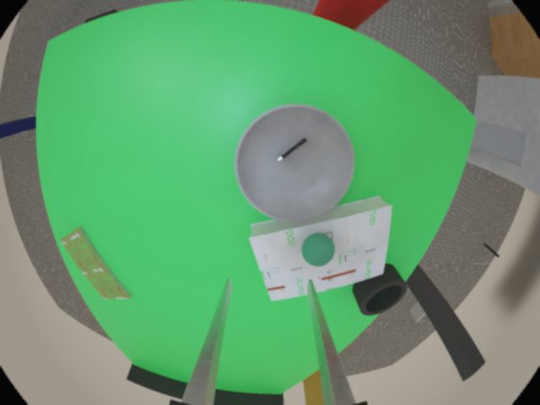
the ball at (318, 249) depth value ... 0.202m
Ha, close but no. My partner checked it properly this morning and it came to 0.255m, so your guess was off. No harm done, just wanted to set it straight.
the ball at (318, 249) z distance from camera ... 0.255m
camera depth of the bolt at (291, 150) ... 0.272m
